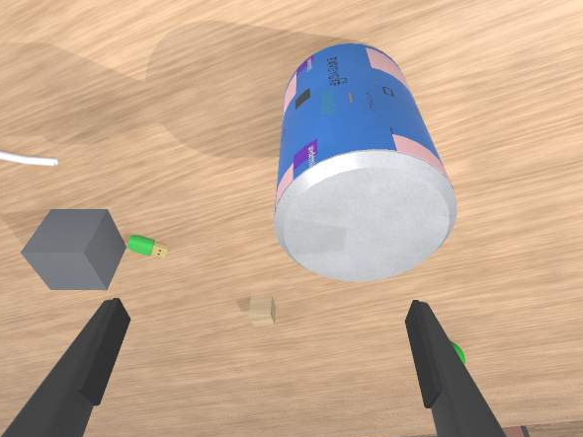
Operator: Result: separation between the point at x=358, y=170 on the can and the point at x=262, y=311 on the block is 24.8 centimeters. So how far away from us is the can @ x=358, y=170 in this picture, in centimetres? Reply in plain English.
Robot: The distance between the lens and the can @ x=358, y=170 is 12.3 centimeters.
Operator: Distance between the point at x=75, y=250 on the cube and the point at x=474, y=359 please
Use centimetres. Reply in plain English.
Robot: Taking depth into account, the point at x=75, y=250 on the cube and the point at x=474, y=359 are 42.8 centimeters apart.
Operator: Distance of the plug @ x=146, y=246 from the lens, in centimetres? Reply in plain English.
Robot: Relative to the camera, the plug @ x=146, y=246 sits at a depth of 29.7 centimeters.
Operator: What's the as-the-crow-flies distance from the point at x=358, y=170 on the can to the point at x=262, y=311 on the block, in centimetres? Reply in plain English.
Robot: From the point at x=358, y=170 on the can to the point at x=262, y=311 on the block it is 24.8 centimeters.
